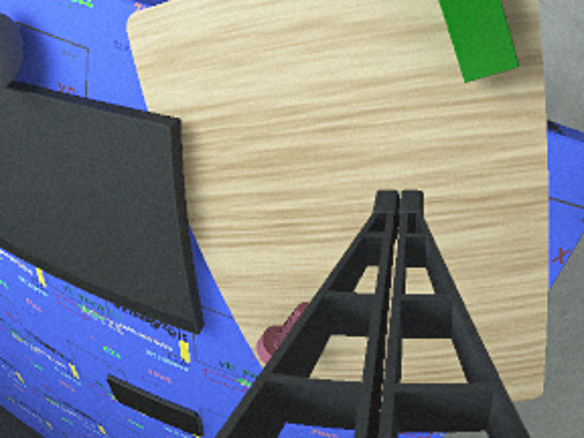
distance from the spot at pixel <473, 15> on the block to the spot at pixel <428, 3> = 3.2cm
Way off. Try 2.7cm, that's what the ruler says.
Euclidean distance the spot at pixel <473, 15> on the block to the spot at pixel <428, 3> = 2.7cm
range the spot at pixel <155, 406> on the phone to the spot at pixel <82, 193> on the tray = 27.5cm
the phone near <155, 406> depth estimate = 46.8cm
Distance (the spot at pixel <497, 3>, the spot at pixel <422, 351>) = 24.4cm
